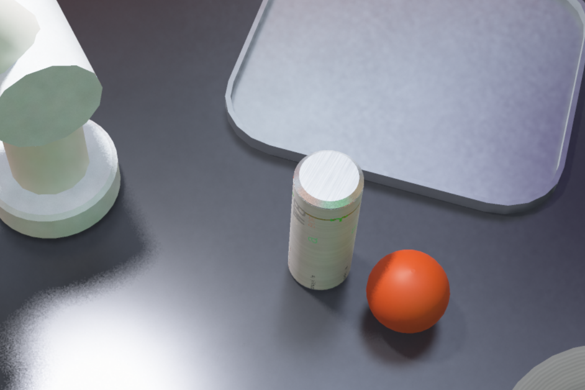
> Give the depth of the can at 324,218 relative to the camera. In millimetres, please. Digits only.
843
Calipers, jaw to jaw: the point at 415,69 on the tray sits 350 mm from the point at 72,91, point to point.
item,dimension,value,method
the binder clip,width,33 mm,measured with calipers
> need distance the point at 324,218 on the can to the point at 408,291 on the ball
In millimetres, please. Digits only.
85
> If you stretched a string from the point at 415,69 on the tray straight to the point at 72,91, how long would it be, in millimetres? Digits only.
350
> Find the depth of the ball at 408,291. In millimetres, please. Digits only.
816
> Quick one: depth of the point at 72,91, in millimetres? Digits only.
773
